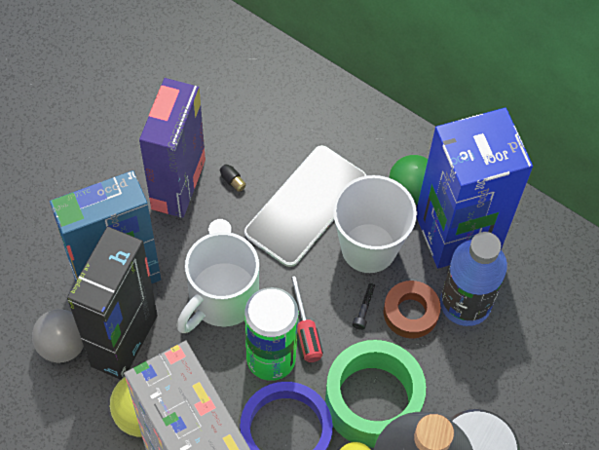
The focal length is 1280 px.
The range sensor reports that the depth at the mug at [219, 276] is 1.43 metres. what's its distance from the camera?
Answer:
1.43 metres
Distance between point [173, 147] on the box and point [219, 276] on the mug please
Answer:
approximately 0.18 metres
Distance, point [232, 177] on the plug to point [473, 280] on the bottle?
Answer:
approximately 0.32 metres
